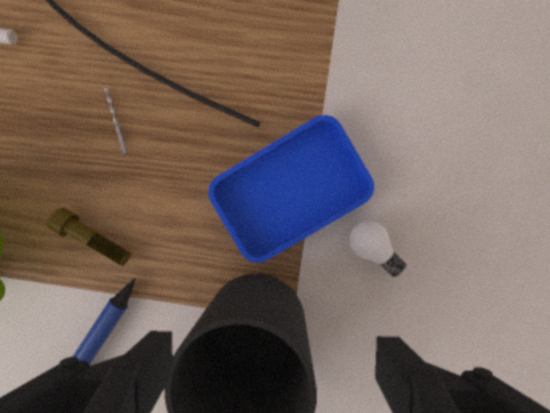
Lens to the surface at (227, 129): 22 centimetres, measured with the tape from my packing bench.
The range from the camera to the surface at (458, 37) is 21.5 centimetres.
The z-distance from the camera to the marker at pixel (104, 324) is 21.3 centimetres.
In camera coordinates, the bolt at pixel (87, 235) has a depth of 21.2 centimetres.
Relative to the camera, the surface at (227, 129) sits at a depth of 22 centimetres.
